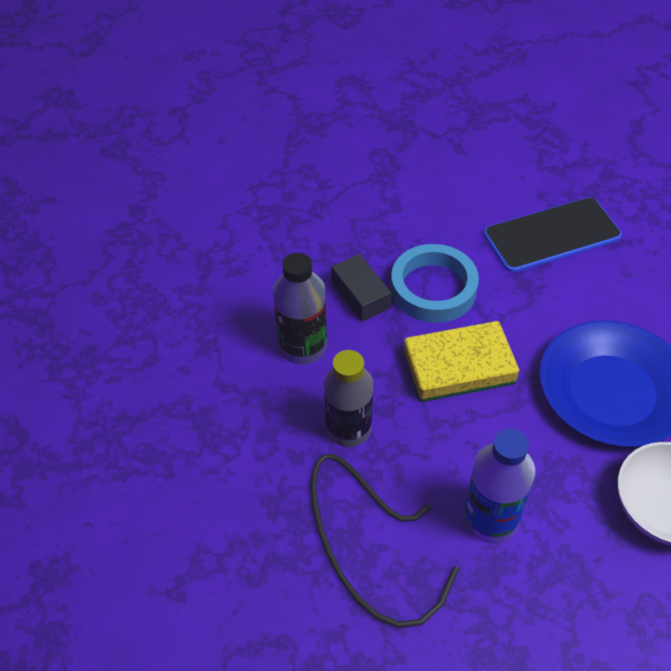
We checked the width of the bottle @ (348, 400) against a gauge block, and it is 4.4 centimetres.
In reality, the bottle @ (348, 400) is 4.4 centimetres wide.
